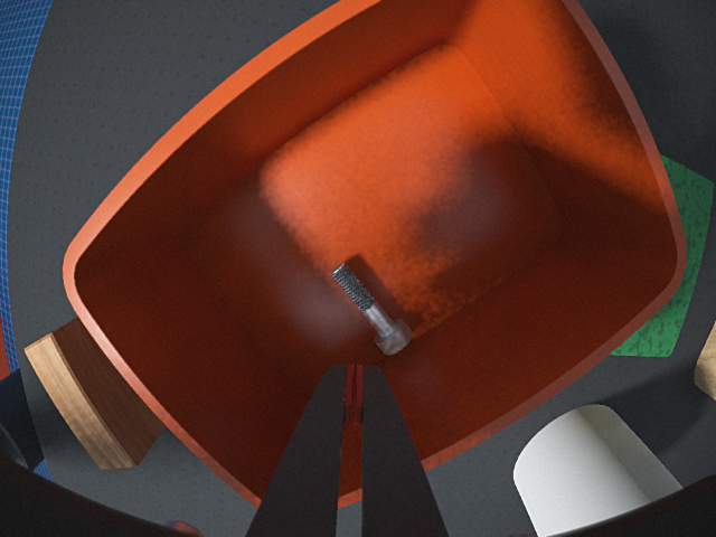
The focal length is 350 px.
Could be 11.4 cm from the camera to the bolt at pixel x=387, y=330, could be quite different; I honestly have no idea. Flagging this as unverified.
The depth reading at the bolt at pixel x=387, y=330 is 14.4 cm.
